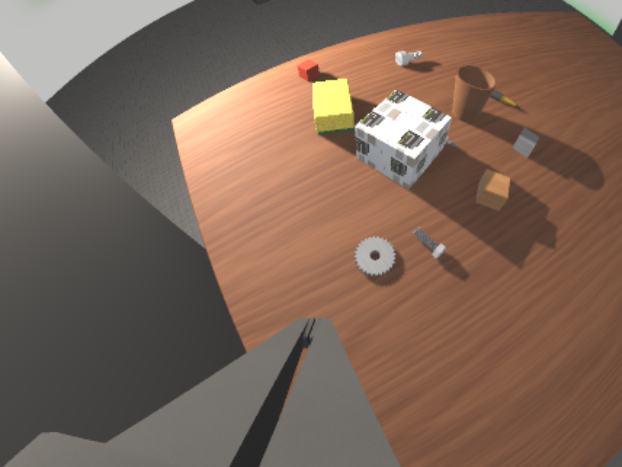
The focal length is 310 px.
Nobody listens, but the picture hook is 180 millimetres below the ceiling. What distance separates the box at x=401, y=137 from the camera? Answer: About 370 millimetres
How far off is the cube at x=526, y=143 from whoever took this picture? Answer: About 388 millimetres
